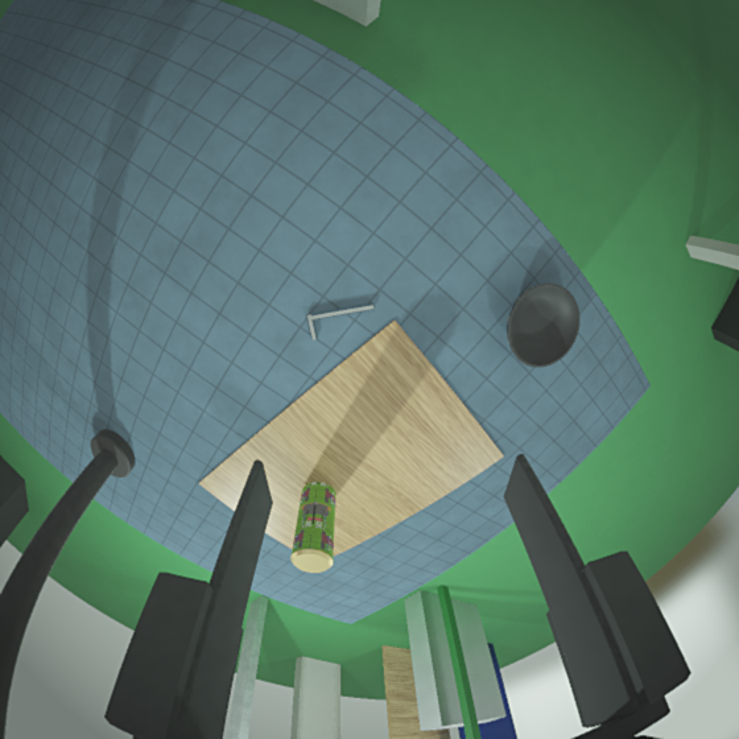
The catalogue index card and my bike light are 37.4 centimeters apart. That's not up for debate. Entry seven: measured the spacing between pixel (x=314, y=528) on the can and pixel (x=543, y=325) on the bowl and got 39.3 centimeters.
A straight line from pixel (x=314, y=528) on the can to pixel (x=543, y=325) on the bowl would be 39.3 centimeters long.
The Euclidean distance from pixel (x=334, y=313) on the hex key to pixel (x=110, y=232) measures 32.6 centimeters.
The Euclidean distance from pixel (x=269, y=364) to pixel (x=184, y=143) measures 30 centimeters.
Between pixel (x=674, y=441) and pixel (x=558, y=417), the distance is 197.3 centimeters.
